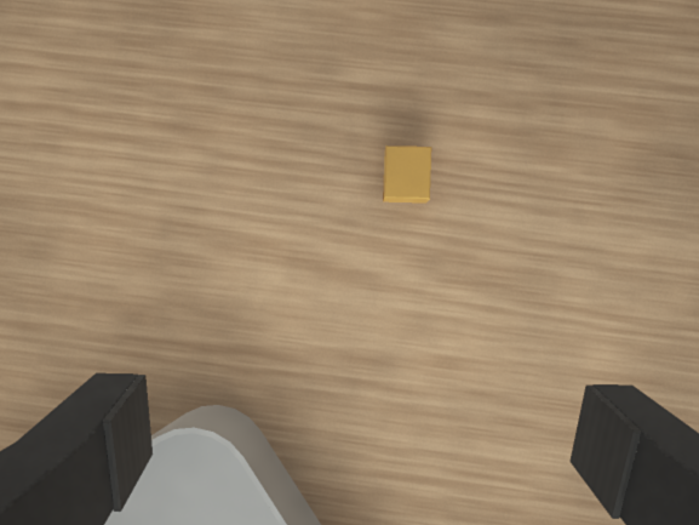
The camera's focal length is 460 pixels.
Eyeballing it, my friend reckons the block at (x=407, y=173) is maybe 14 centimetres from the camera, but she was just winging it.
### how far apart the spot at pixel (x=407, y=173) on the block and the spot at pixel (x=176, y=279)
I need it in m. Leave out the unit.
0.112

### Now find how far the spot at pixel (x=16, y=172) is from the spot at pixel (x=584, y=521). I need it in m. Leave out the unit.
0.297

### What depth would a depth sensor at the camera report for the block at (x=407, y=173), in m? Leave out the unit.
0.194

